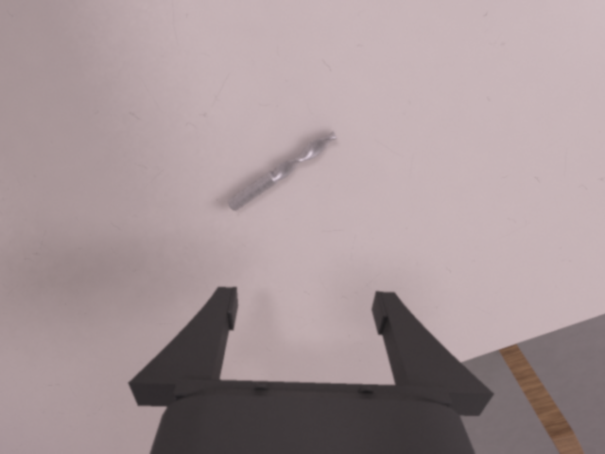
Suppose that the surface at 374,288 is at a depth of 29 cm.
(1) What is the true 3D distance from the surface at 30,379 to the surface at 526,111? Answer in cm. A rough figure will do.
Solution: 54 cm
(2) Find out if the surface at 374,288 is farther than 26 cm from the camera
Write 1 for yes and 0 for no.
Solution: 1
